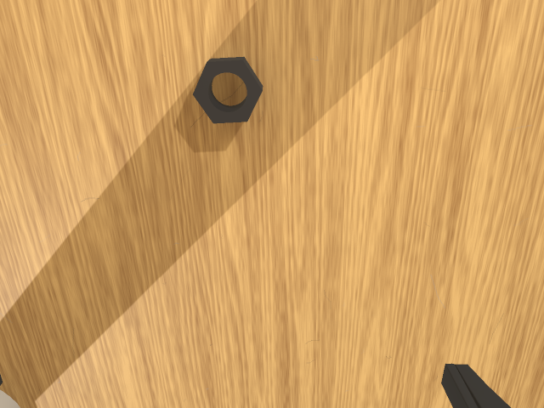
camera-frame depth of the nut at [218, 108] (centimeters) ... 23.4
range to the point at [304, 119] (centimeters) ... 25.2
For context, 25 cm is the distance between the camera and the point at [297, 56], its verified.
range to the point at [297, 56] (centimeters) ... 25
